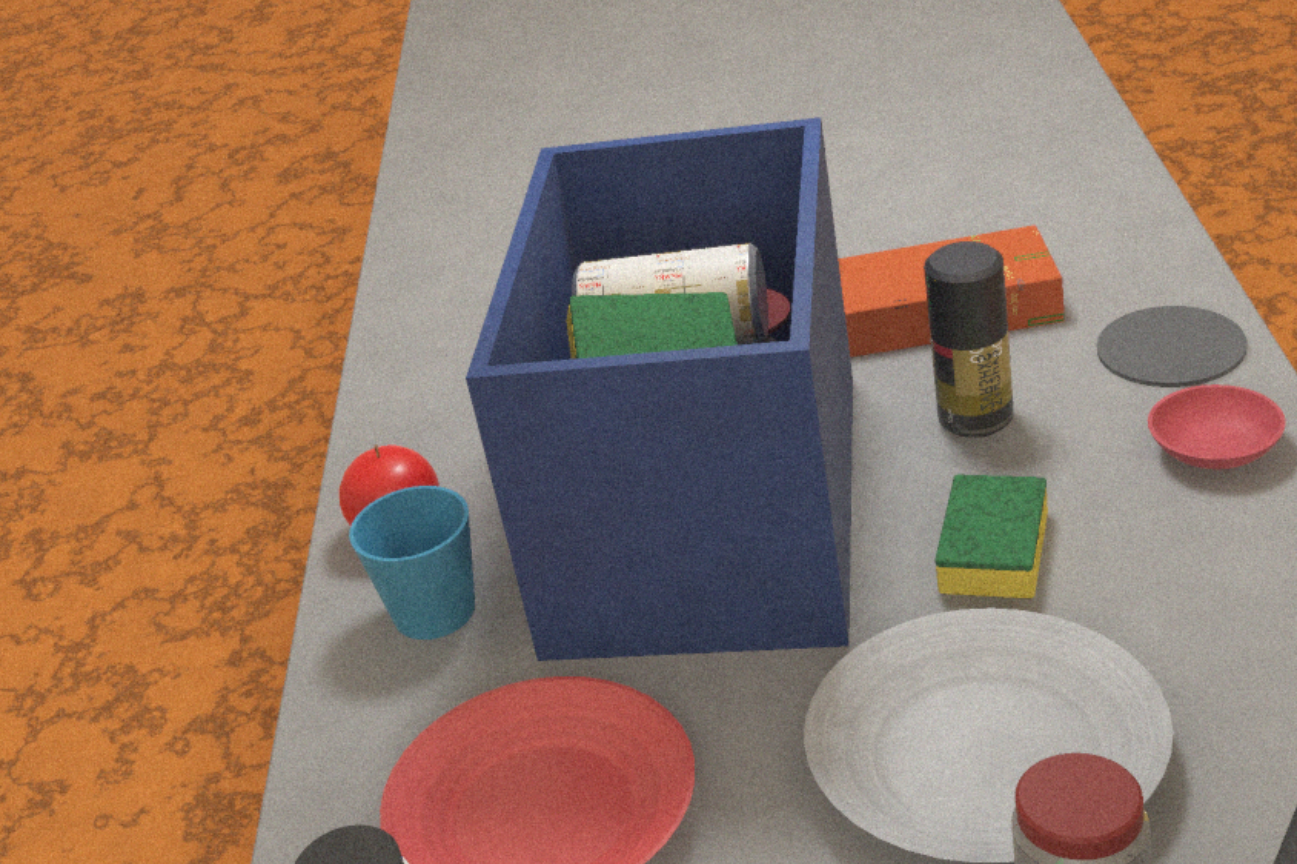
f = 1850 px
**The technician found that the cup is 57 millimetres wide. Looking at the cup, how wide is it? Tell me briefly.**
Measured across, the cup comes to 57 millimetres.

